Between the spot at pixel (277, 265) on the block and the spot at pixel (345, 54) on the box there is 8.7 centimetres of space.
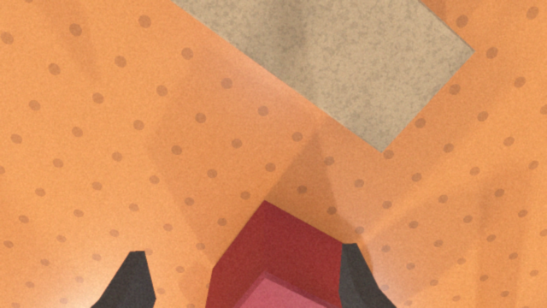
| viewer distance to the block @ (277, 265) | 14.3 centimetres |
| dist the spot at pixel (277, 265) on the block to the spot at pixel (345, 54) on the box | 8.7 centimetres |
